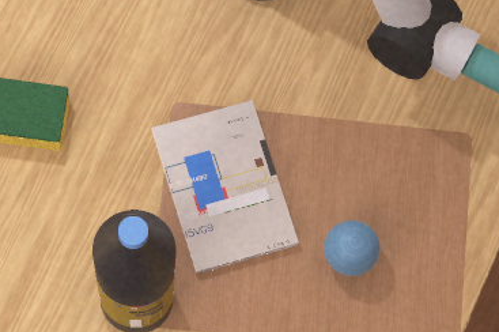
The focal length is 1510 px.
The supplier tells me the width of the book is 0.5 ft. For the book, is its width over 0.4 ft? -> yes
